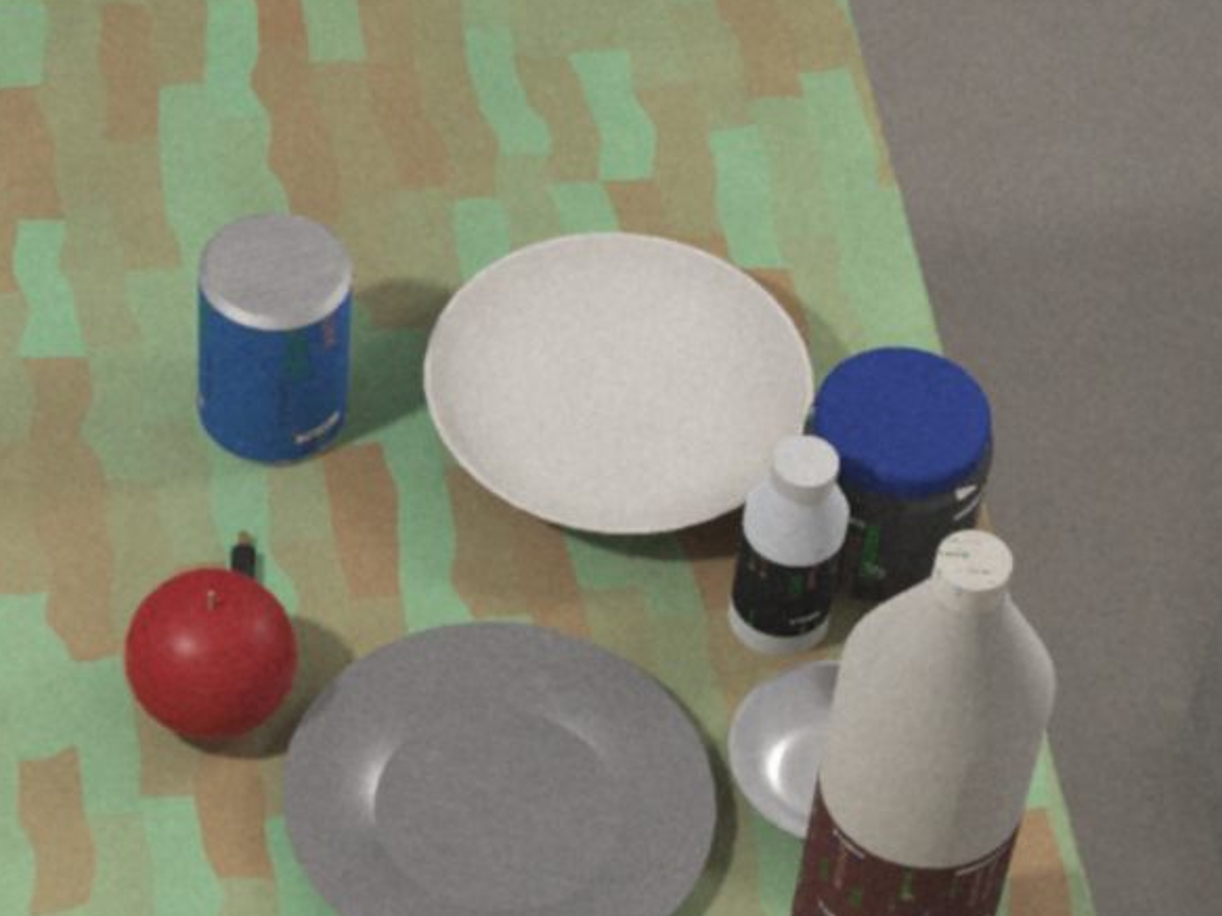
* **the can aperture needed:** 0.07m
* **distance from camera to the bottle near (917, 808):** 1.87m
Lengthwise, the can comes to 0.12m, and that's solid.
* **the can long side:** 0.12m
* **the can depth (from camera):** 2.06m
